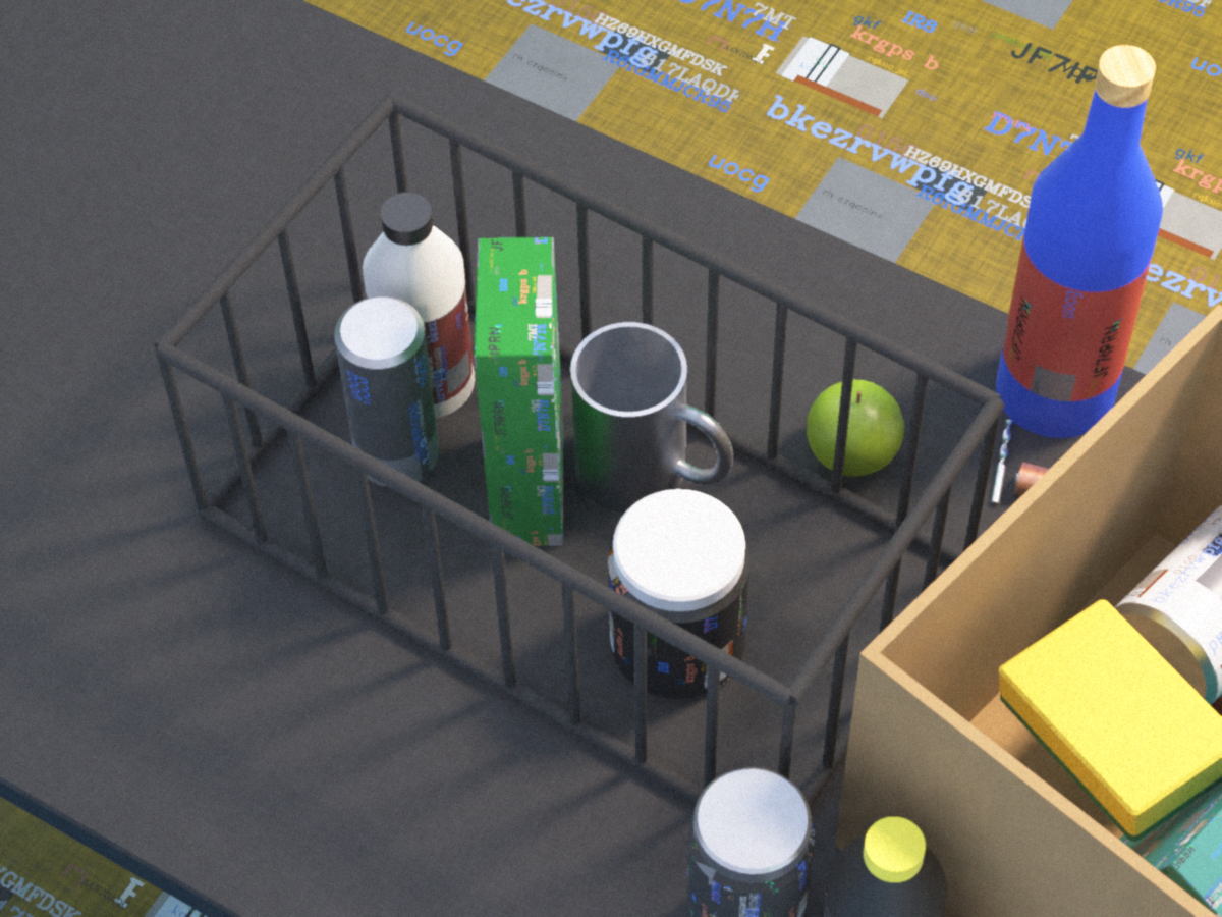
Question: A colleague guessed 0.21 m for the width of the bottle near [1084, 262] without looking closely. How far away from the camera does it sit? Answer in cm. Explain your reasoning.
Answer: Actual size ≈ 7.5 cm
Edges: (1024, 228), (1152, 253)
Size in the image = √((1152 − 1024)² + (253 − 228)²) = 130 px
Focal length ≈ 2570 px
Depth = focal length × actual size ÷ size in the image = 2570 × 7.5 ÷ 130 = 148.3 cm
